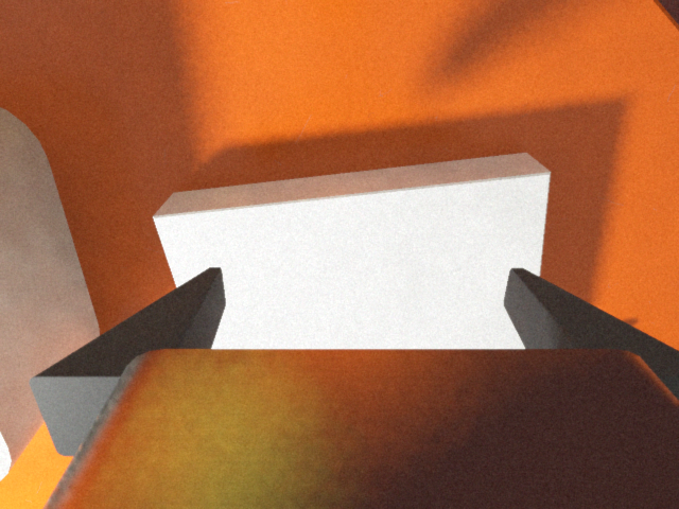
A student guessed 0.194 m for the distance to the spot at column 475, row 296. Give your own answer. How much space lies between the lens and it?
roughly 0.217 m
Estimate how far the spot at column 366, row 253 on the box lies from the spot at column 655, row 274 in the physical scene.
roughly 0.161 m
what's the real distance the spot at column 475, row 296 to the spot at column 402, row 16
roughly 0.126 m
